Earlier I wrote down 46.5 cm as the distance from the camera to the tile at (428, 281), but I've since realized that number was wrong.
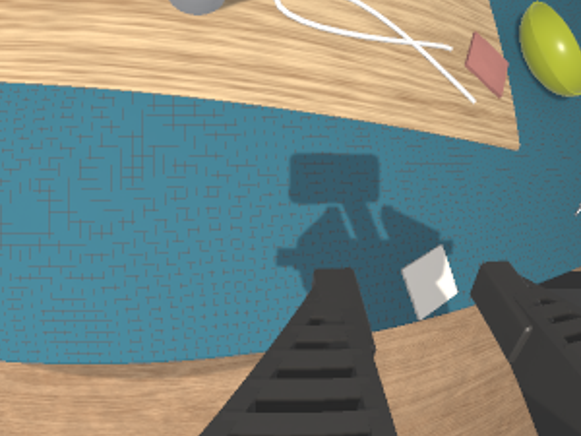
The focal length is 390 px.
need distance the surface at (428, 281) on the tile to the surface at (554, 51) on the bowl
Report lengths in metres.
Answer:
I'd say 0.438 m.
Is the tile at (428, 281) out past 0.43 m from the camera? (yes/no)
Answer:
no
